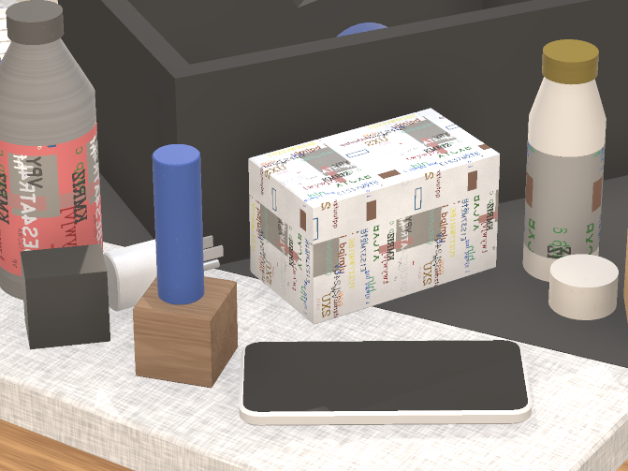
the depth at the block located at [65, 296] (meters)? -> The distance from the camera to the block located at [65, 296] is 1.28 m.
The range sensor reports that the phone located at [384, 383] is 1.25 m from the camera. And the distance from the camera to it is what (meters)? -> Measured from the camera, the phone located at [384, 383] is 1.25 m away.
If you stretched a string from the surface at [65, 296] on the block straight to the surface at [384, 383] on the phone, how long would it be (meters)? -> The straight-line distance between the surface at [65, 296] on the block and the surface at [384, 383] on the phone is 0.18 m.
